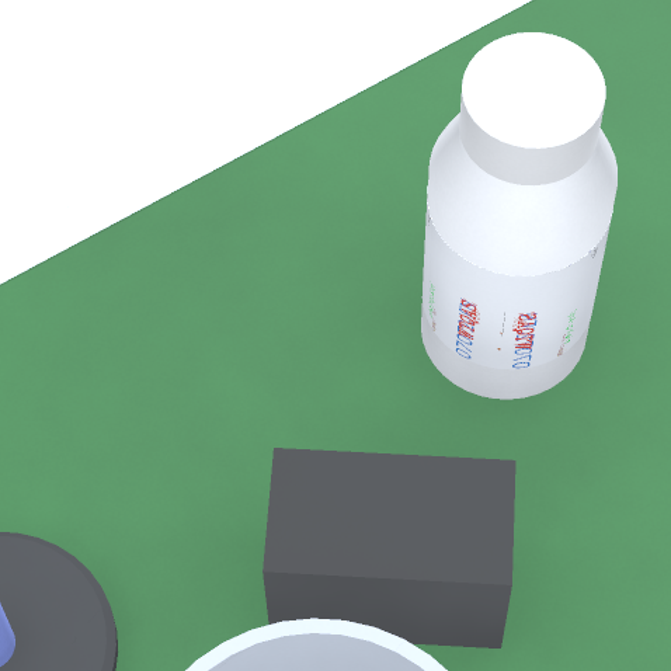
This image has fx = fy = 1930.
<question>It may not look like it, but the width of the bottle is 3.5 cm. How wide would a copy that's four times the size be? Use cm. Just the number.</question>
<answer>14</answer>
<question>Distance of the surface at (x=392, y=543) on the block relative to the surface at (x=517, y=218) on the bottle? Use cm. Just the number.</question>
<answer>6.6</answer>
